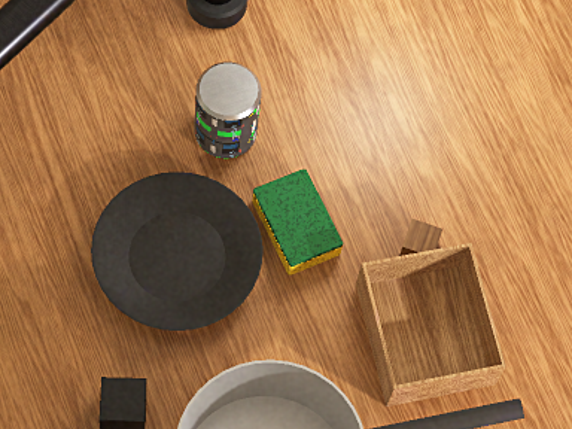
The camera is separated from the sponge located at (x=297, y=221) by 2 m.
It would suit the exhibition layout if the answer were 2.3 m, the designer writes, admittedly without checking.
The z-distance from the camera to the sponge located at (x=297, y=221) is 2 m.
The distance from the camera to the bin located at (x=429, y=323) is 2 m.
